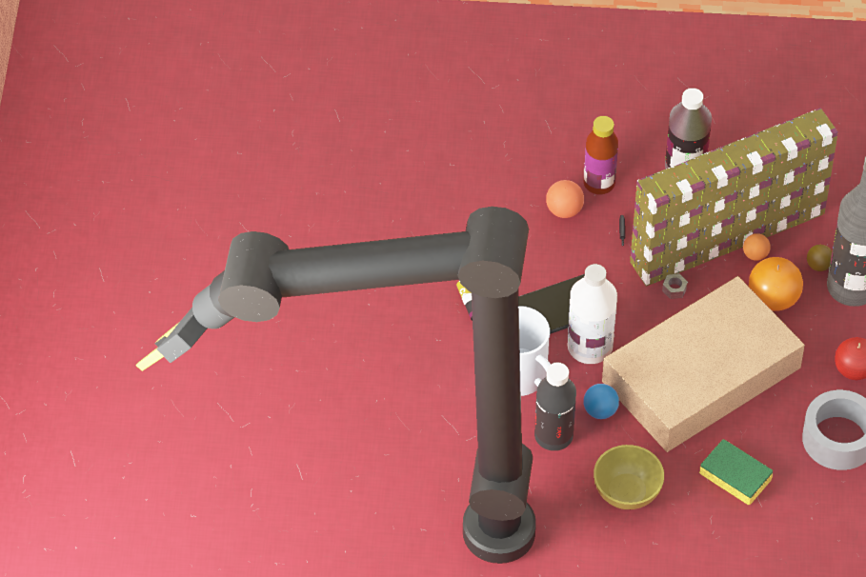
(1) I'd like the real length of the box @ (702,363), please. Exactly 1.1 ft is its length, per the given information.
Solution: 1.1 ft
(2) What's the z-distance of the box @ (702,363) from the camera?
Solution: 20 ft
